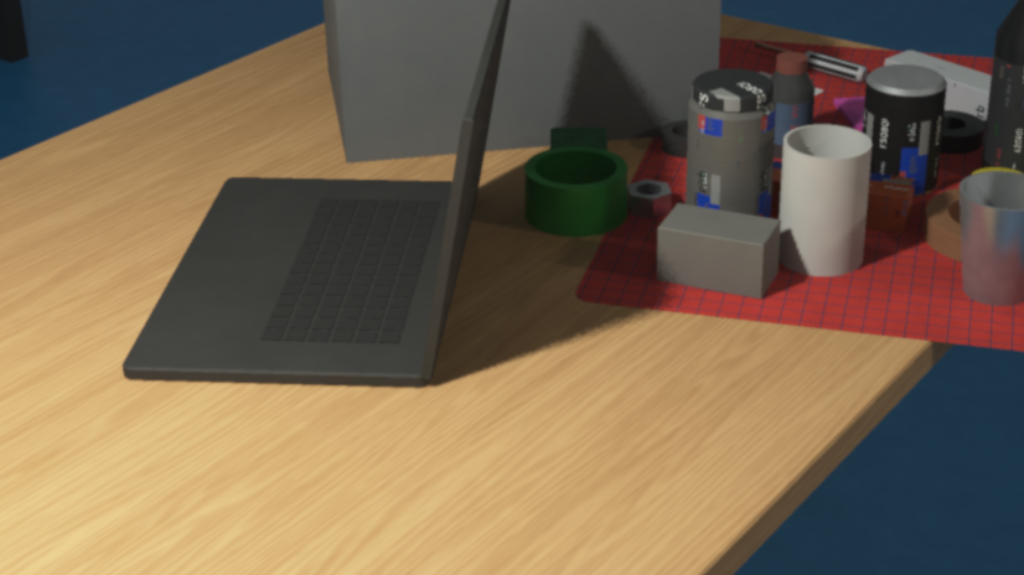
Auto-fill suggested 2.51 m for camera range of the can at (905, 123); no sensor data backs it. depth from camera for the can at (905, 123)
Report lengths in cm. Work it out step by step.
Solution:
Real span ≈ 10.4 cm
Edges: (897, 174), (908, 65)
Span in the image = √((908 − 897)² + (174 − 65)²) = 110 px
Focal length ≈ 1730 px
Distance = focal length × real span ÷ span in the image = 1730 × 10.4 ÷ 110 = 163.6 cm
